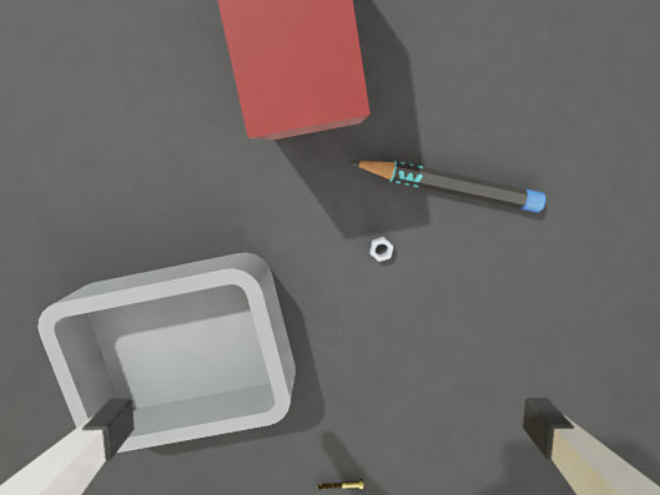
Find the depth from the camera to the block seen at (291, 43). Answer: 134 mm.
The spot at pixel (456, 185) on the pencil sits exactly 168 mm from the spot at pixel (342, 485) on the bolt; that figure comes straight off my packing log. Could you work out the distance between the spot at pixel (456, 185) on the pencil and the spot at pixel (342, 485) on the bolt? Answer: 168 mm.
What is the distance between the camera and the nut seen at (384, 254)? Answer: 207 mm.
